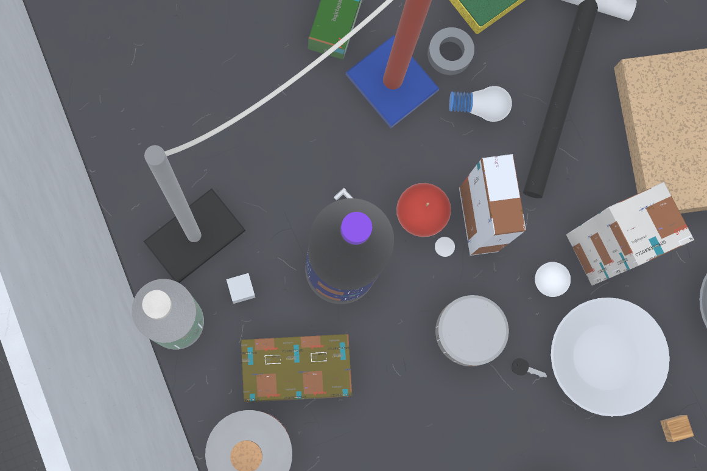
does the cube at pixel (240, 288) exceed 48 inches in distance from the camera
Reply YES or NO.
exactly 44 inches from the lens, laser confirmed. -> NO.
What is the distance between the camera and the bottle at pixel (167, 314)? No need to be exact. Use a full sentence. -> Seen from the camera, the bottle at pixel (167, 314) lies at a depth of 38 inches.
